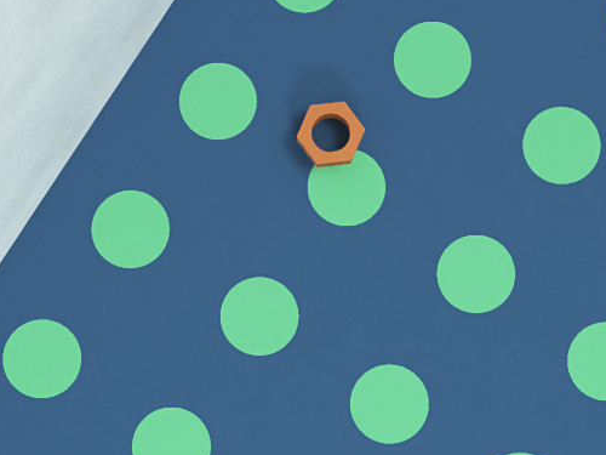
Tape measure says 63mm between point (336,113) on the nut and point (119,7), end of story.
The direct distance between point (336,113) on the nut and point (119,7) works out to 63mm.
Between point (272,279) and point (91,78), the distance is 63mm.
